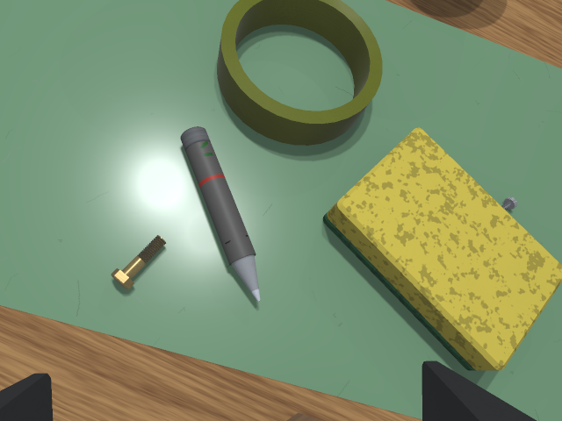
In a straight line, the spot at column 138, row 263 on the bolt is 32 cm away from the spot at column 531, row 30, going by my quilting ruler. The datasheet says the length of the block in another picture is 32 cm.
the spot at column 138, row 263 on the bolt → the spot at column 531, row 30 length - 32 cm.
